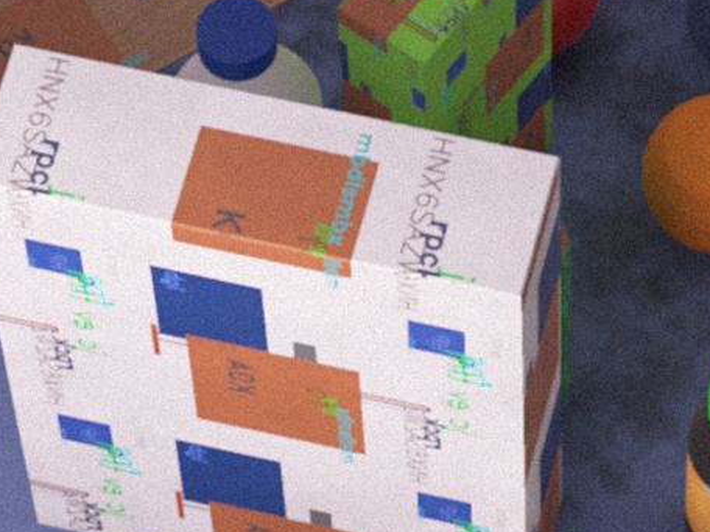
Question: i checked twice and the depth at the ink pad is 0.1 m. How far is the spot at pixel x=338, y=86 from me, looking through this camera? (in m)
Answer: 2.21 m.

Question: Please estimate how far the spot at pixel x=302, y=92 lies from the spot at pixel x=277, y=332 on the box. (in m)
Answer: 0.15 m.

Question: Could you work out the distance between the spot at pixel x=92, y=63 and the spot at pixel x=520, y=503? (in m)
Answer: 0.24 m.

